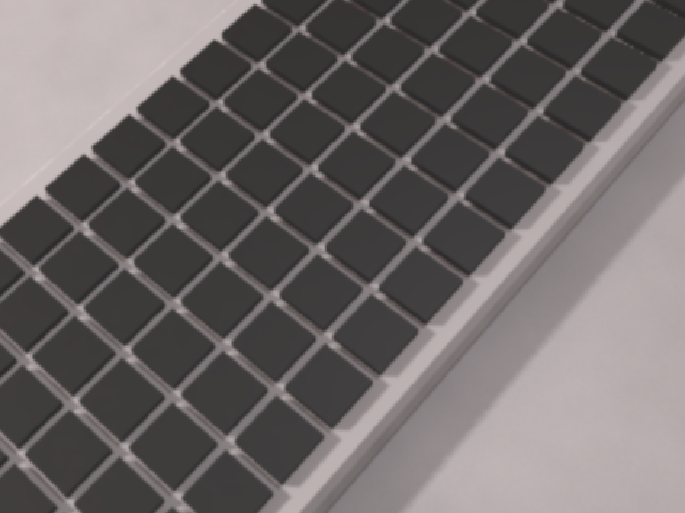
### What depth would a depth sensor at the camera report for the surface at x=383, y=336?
Around 29.2 centimeters.

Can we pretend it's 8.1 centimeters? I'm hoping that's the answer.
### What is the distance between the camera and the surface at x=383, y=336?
That's 29.2 centimeters.

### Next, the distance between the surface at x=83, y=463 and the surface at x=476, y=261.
I get 11.6 centimeters.

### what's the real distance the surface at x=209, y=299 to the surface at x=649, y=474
I get 12.1 centimeters.

